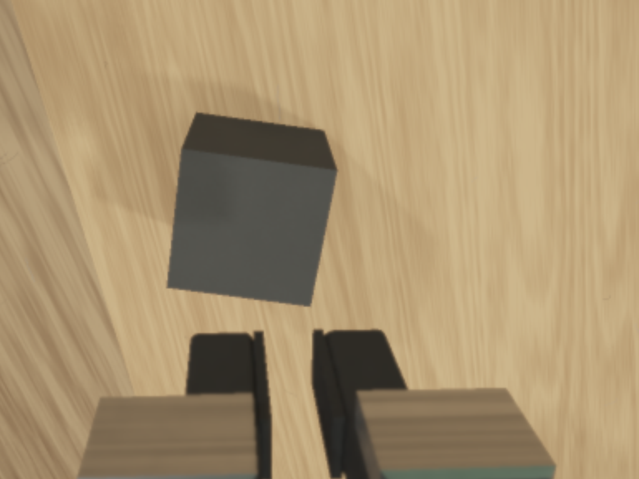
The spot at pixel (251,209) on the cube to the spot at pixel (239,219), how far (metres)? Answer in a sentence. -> Going straight from the spot at pixel (251,209) on the cube to the spot at pixel (239,219) covers 0.004 meters.
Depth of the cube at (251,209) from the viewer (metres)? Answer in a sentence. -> The cube at (251,209) sits 0.159 meters from the camera.
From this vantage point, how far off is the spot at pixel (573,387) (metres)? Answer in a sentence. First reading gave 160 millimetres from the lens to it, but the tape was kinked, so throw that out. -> In camera coordinates, the spot at pixel (573,387) has a depth of 0.234 meters.
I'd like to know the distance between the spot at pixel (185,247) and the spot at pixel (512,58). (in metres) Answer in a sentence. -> The Euclidean distance from the spot at pixel (185,247) to the spot at pixel (512,58) measures 0.103 meters.
